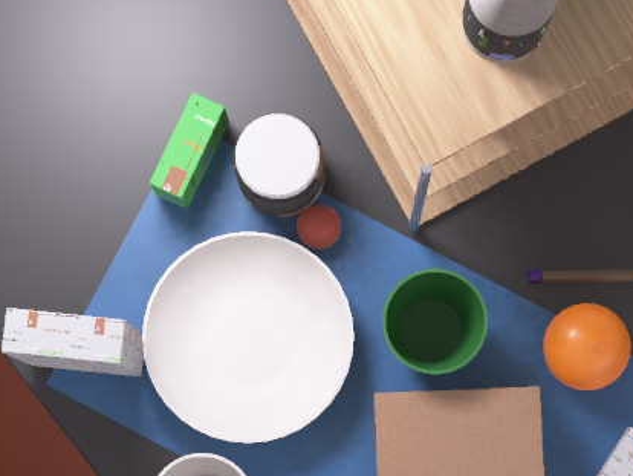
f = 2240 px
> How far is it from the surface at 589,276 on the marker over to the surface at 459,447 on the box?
About 0.21 m.
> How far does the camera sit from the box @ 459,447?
Roughly 1.91 m from the viewpoint.
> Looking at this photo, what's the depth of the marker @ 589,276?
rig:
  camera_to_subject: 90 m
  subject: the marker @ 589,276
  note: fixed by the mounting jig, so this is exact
It looks closer to 2 m, so I'd double-check that 90 m.
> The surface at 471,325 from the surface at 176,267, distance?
The distance is about 0.26 m.
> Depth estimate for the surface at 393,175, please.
It's roughly 2.01 m from the lens.
